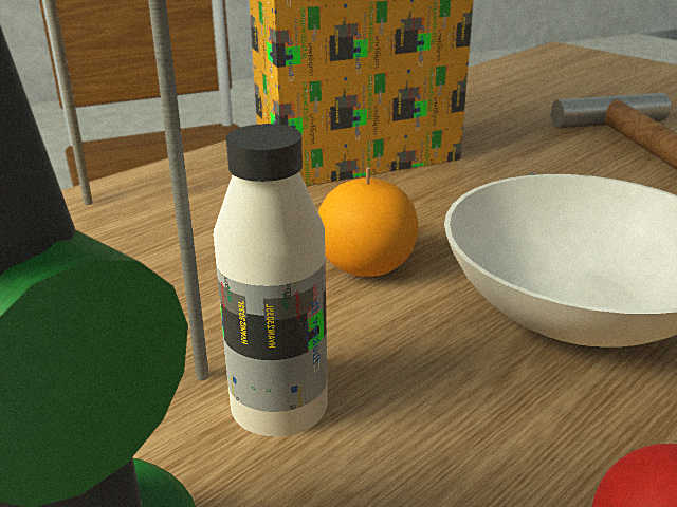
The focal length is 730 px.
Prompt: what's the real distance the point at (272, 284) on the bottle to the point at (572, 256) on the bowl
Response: It comes to 24.6cm.

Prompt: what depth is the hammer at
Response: Its depth is about 66.3cm.

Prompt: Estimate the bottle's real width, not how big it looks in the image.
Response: 4.5cm or so.

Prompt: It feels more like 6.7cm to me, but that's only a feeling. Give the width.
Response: Probably around 4.5cm.

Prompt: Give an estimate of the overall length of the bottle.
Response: I'd put the bottle at 14.2cm.

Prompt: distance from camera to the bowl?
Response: It's about 46.8cm away.

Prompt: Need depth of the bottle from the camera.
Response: I'd say 29.7cm.

